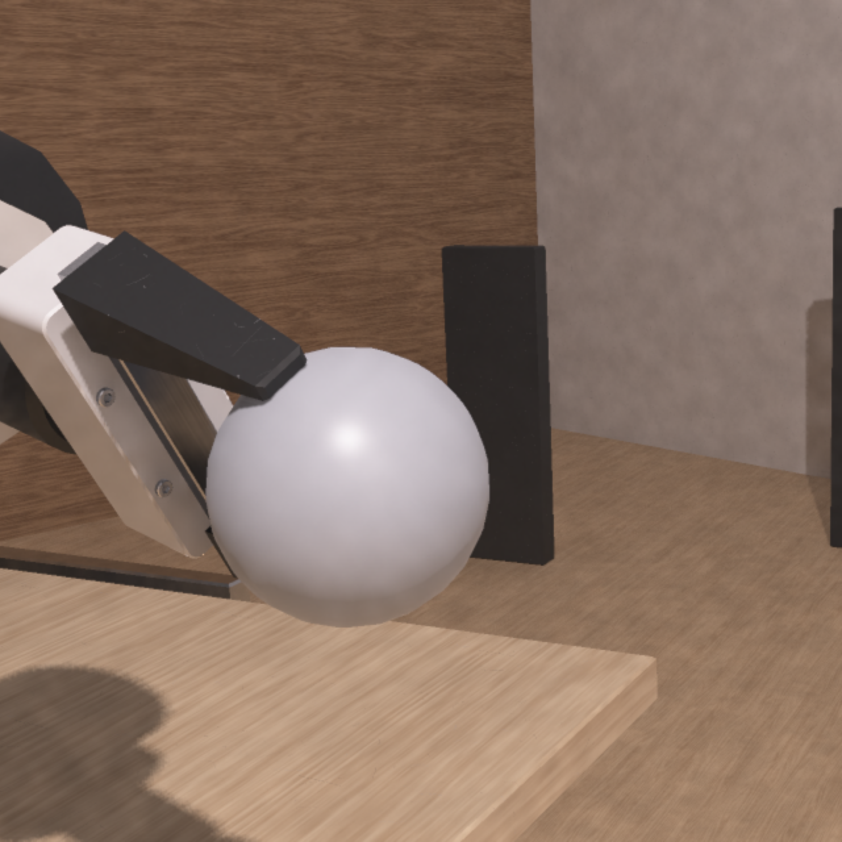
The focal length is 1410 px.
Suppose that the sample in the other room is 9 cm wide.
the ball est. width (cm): 6
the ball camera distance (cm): 30
